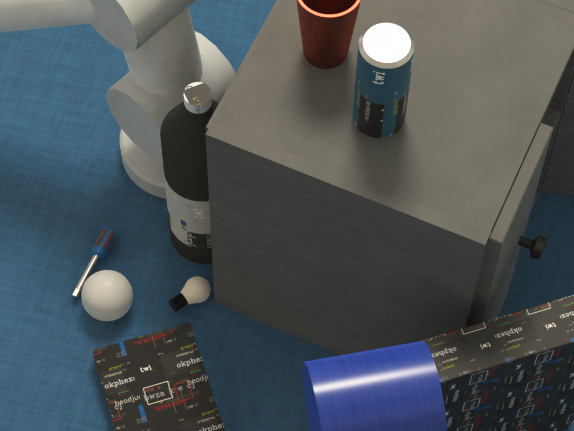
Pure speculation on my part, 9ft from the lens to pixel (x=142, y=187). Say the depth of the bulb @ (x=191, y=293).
Approximately 7ft.

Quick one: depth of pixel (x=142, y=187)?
Approximately 7ft.

